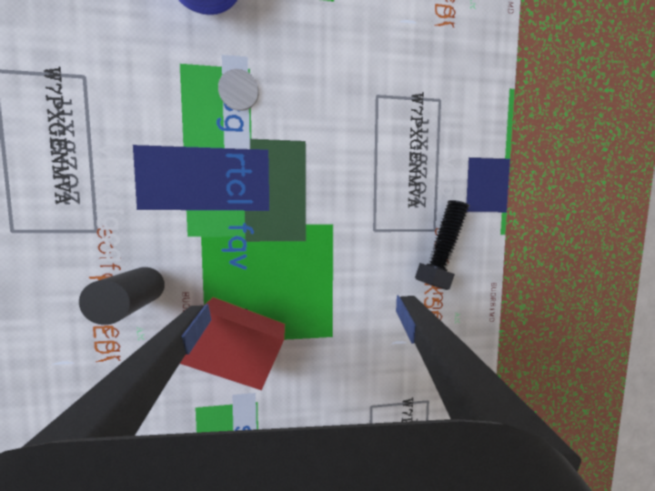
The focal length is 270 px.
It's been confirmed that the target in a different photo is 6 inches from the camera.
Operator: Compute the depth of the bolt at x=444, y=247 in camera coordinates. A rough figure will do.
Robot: 6 inches
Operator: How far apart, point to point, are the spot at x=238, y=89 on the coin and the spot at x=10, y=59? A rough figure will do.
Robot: 4 inches
